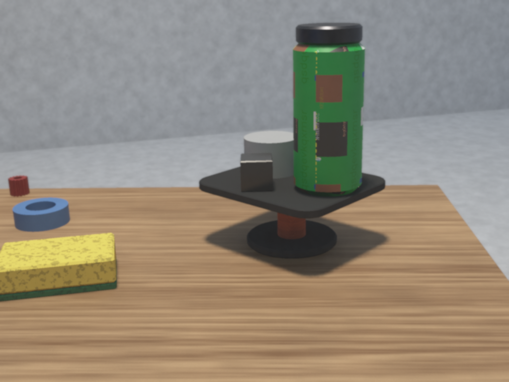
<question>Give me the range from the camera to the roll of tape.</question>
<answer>roughly 27.2 inches</answer>
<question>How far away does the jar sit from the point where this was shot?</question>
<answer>roughly 21.7 inches</answer>
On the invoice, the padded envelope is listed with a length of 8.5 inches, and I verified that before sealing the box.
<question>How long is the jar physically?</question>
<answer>roughly 5.8 inches</answer>
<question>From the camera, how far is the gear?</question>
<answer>roughly 31.9 inches</answer>
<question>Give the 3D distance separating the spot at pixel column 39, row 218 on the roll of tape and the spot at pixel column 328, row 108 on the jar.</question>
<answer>roughly 13.2 inches</answer>
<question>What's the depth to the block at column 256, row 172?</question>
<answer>roughly 23.3 inches</answer>
